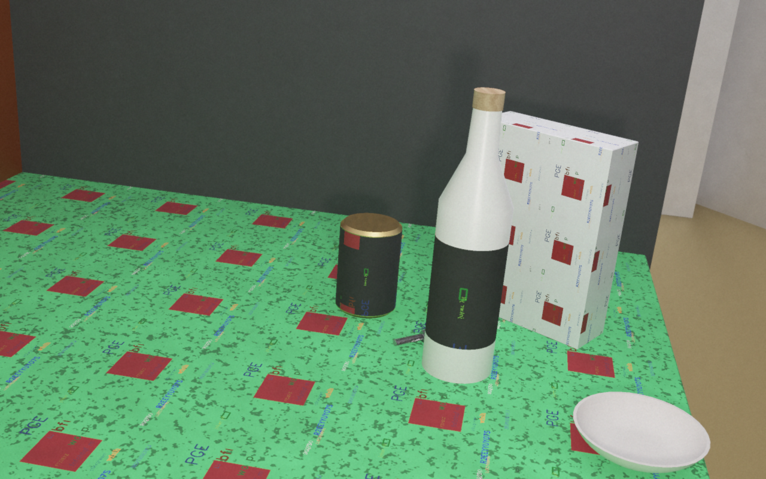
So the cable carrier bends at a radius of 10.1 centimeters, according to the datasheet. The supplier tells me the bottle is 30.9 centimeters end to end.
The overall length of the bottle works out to 30.9 centimeters.
